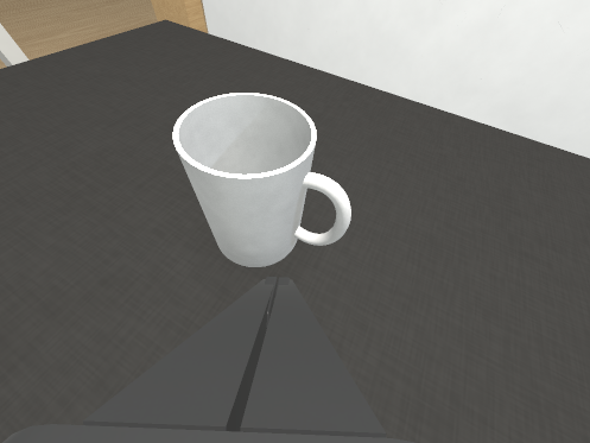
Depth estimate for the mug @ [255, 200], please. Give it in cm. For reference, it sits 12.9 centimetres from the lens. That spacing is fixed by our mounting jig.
12.9 centimetres.
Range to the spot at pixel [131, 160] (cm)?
27.4 centimetres.
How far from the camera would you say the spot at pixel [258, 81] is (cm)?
41.2 centimetres.
